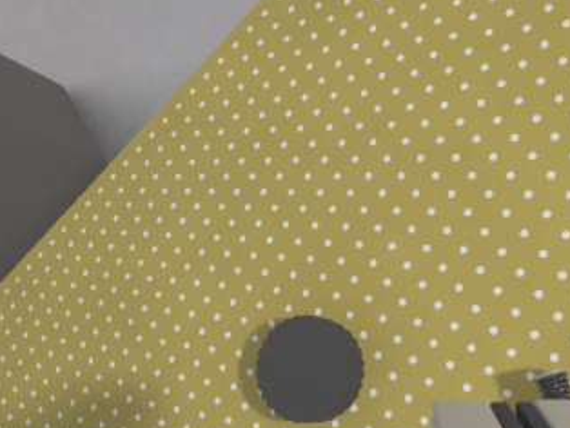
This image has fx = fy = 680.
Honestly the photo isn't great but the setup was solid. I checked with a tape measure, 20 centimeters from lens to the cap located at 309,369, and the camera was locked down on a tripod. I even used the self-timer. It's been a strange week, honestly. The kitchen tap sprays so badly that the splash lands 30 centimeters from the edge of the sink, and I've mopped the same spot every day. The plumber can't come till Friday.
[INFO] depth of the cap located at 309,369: 20 centimeters
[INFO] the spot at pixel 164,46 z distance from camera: 127 centimeters
